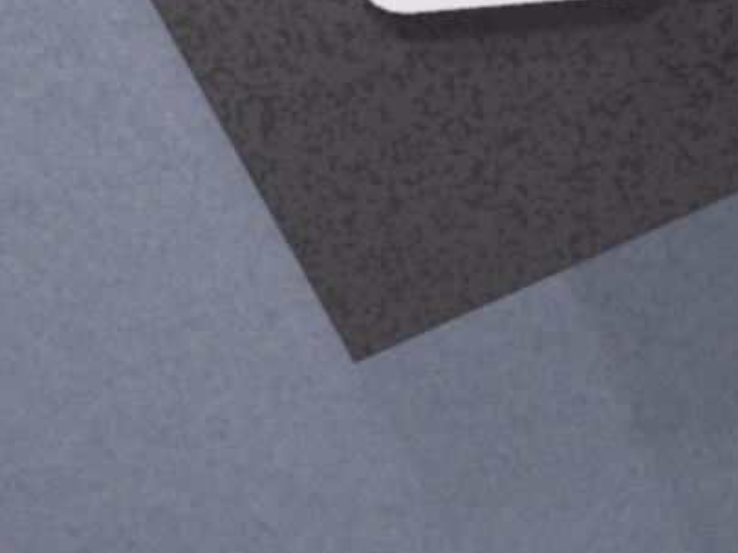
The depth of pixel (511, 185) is 421 mm.
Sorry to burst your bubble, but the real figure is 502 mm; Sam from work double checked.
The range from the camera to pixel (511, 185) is 502 mm.
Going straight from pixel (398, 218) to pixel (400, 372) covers 1101 mm.
